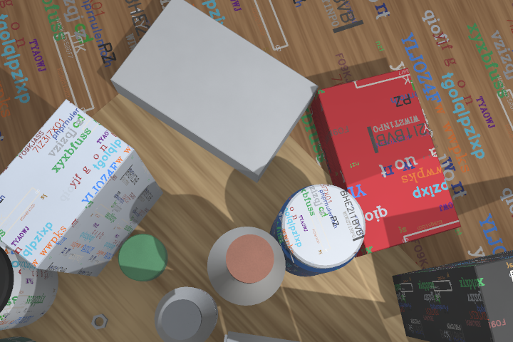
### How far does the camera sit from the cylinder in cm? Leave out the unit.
58.3

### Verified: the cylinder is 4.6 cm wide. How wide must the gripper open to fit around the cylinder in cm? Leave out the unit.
4.6

